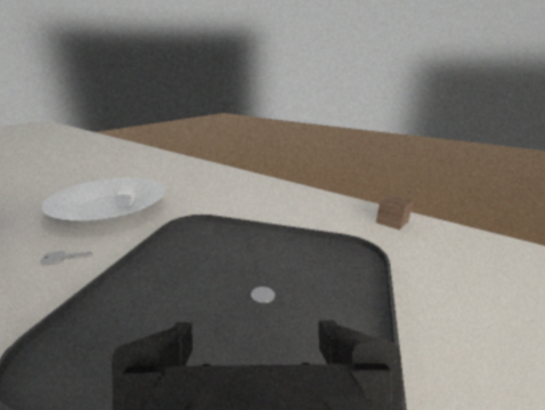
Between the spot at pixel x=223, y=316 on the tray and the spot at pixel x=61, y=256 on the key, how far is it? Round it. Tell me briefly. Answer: Roughly 18 cm.
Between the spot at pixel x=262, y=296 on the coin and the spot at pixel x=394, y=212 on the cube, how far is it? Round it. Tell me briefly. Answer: Around 20 cm, point to point.
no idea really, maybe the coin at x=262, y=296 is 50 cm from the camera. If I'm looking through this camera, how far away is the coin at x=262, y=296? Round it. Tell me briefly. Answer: Somewhere near 25 cm.
